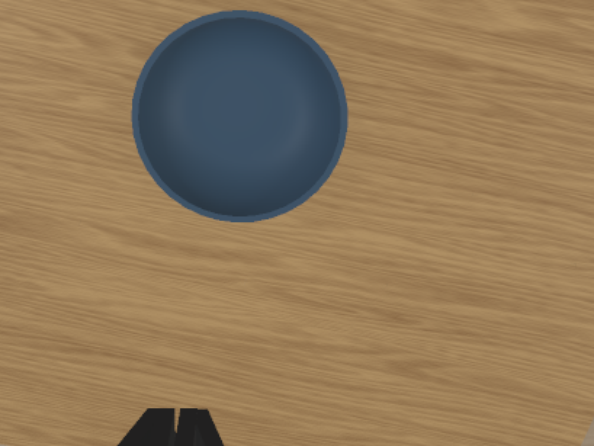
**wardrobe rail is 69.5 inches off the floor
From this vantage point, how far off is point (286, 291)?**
14.8 inches or so.

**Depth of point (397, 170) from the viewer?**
Point (397, 170) sits about 13.9 inches away.

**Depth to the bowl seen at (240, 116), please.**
I'd say 13.2 inches.

